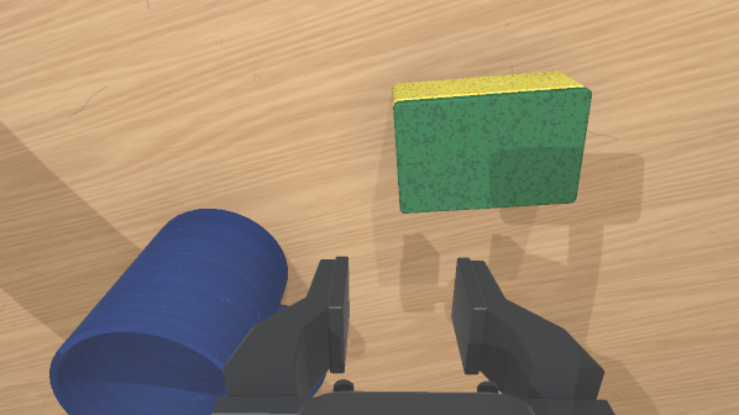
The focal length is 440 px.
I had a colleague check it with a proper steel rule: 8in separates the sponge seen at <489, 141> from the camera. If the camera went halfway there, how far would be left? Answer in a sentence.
That would be 4in.
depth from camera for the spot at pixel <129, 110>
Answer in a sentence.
The distance from the camera to the spot at pixel <129, 110> is 9.6in.
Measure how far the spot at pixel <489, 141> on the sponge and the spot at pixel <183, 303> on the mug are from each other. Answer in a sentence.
The 3D distance between the spot at pixel <489, 141> on the sponge and the spot at pixel <183, 303> on the mug comes to 6.2in.
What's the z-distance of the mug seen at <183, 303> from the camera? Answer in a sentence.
The distance from the camera to the mug seen at <183, 303> is 7.9in.
